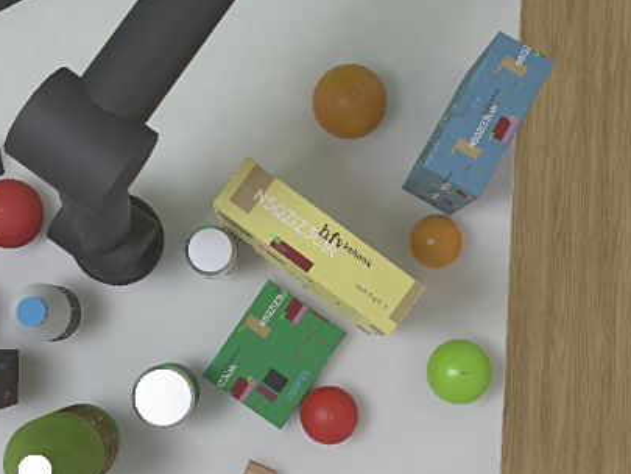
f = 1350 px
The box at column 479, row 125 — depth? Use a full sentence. The box at column 479, row 125 has a depth from the camera of 52.4 inches.
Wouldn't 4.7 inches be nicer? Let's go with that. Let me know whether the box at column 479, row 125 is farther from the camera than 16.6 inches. Yes
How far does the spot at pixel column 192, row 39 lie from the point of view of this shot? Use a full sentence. The z-distance from the camera to the spot at pixel column 192, row 39 is 39.8 inches.
